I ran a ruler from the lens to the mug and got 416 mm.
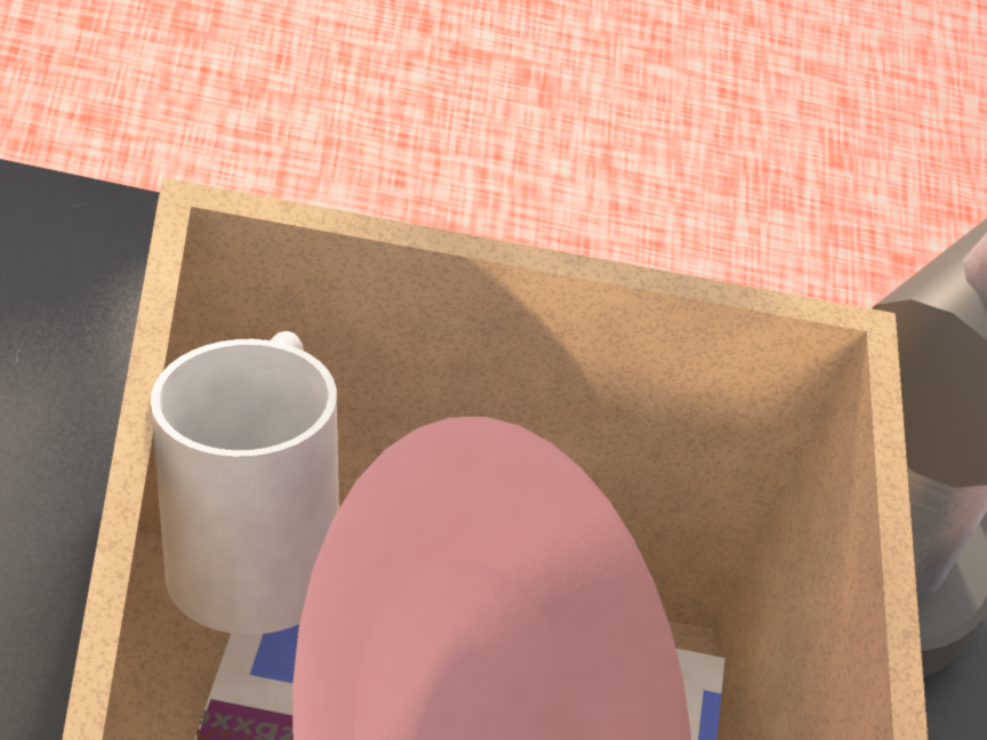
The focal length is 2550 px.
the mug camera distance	416 mm
